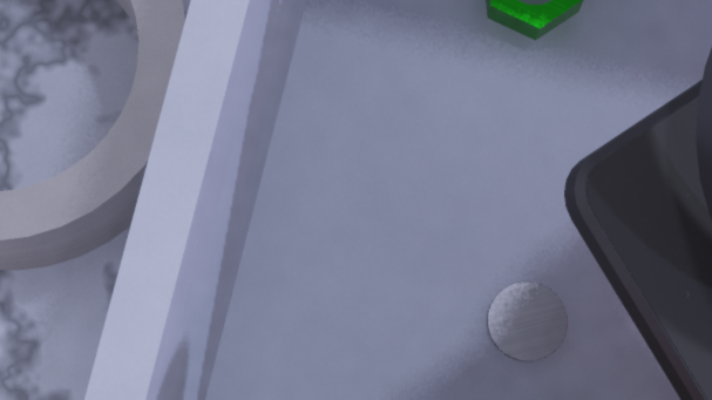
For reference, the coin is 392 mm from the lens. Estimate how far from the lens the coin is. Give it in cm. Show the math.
Depth = 39.2 cm (your figure)
So the depth is 39.2 cm.
